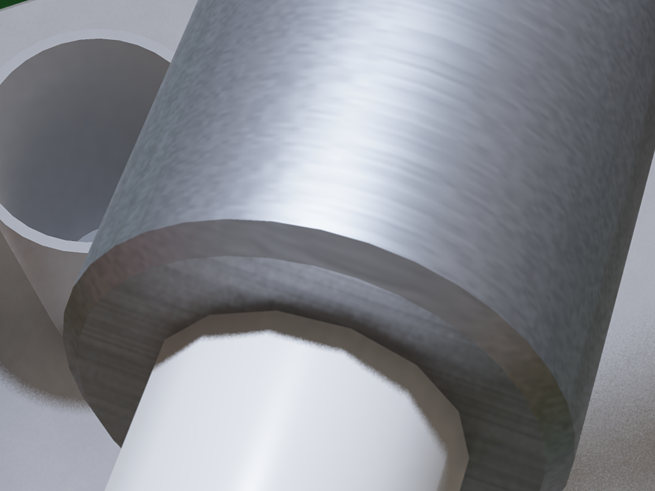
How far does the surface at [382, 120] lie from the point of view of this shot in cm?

About 30.4 cm.

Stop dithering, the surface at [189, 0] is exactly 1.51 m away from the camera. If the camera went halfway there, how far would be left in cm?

Going by the figure you gave, it's 75.5 cm.

